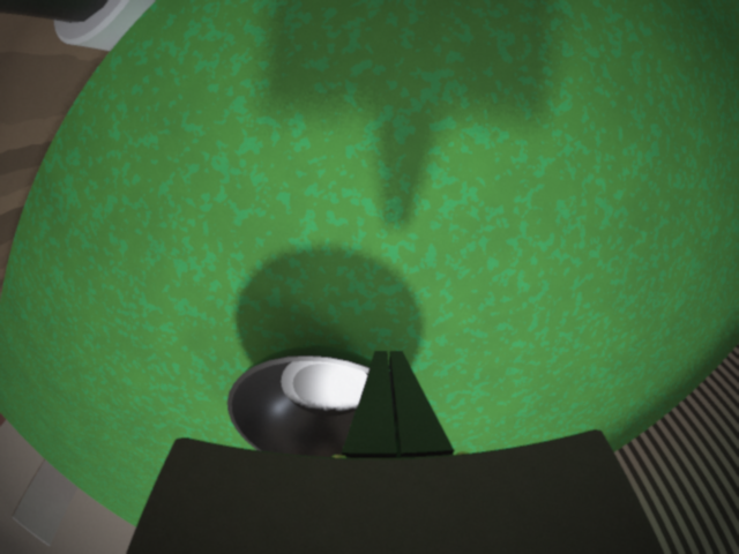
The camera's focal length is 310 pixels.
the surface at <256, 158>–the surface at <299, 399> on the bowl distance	6 inches
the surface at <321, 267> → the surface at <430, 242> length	2 inches
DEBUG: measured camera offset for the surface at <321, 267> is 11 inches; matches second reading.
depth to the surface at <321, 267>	11 inches
